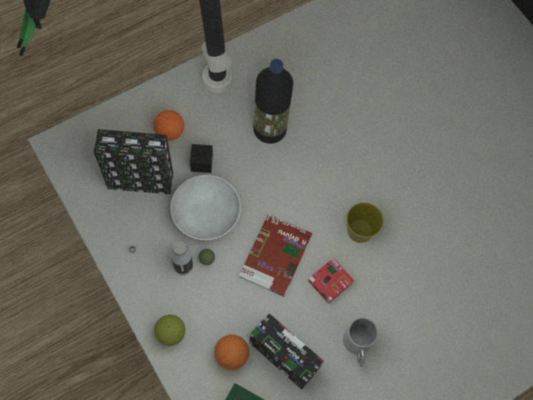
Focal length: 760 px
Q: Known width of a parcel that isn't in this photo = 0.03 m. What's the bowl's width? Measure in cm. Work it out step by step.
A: Distance from the camera ~ 186.9 cm
Edge pixels: (170, 207), (240, 207)
Span in the image = 240 - 170 = 70 px
True span = distance from the camera * span in the image / focal length = 186.9 * 70 / 760 = 17.2 cm
